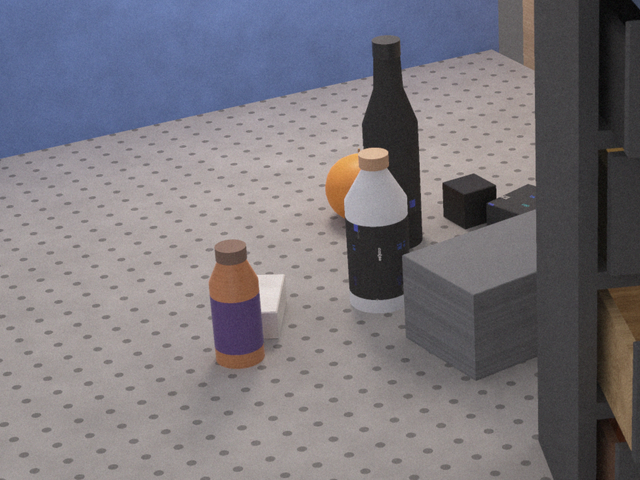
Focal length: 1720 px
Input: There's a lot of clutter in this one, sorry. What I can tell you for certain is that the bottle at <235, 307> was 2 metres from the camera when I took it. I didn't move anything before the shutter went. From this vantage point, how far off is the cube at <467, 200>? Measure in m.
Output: 2.34
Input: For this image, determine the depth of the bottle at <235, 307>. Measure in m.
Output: 2
